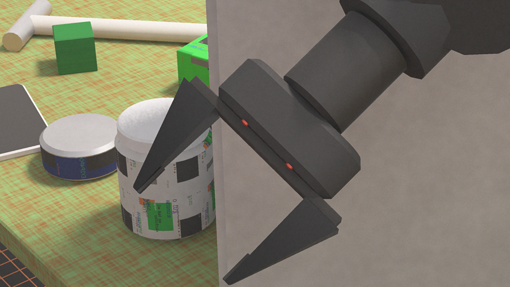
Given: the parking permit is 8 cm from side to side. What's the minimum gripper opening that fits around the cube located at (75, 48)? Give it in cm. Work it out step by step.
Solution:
Depth ≈ 118.8 cm
Opposite edges: (55, 50), (94, 45)
Span in the image = √((94 − 55)² + (50 − 45)²) = 39 px
Focal length ≈ 1010 px
True span = depth × span in the image / focal length = 118.8 × 39 / 1010 = 4.6 cm
